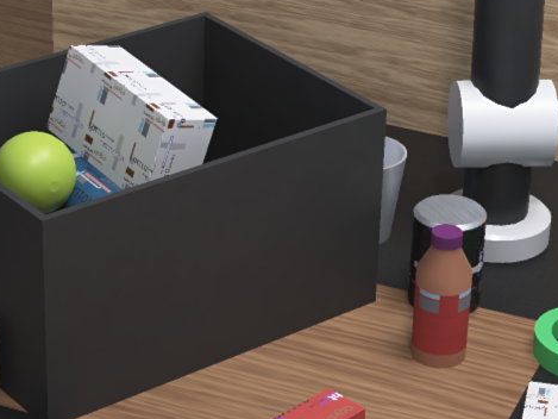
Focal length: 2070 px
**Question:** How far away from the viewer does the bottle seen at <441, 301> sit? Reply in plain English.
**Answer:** 2 metres.

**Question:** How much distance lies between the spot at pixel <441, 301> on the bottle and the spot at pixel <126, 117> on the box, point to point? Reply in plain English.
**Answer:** Straight line: 0.35 metres.

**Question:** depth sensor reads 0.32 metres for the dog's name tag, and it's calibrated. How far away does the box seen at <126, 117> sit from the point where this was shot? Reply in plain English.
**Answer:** Approximately 2 metres.

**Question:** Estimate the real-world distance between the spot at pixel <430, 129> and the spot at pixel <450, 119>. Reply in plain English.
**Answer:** It comes to 0.27 metres.

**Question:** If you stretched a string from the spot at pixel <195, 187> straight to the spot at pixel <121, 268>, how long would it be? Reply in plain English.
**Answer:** ~0.1 metres

